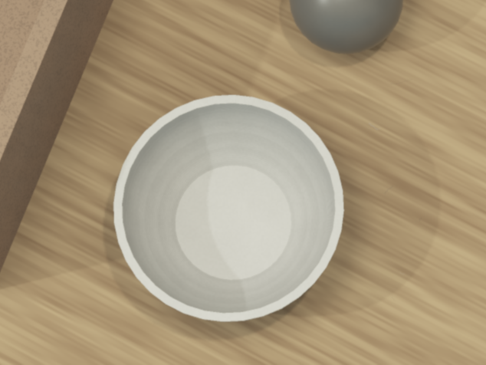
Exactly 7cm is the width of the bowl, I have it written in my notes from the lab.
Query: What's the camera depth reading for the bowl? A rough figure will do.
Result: 82cm
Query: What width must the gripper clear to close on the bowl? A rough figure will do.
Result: 7cm
